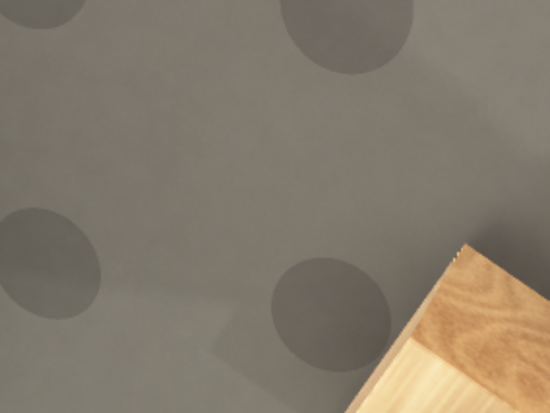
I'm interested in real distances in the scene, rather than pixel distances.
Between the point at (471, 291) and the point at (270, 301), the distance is 1.5 inches.
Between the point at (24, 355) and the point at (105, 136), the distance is 1.7 inches.
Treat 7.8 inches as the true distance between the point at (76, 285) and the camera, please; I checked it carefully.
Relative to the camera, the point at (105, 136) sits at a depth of 7.4 inches.
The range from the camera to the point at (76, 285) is 7.8 inches.
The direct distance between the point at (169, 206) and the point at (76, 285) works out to 0.9 inches.
